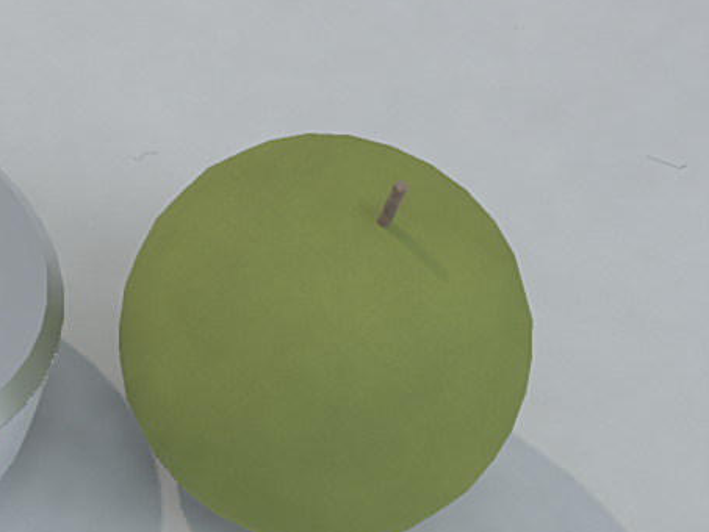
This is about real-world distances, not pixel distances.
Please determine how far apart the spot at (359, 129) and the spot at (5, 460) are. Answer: About 13.3 centimeters
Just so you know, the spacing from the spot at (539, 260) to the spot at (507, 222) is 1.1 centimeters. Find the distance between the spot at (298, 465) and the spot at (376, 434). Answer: About 1.5 centimeters
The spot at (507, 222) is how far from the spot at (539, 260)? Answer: 1.1 centimeters
